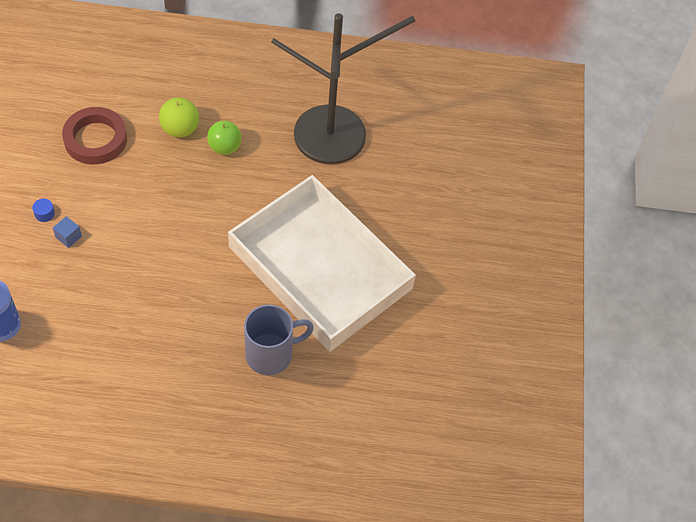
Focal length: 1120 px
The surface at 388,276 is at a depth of 191 cm.
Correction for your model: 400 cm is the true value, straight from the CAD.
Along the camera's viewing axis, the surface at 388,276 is 400 cm out.
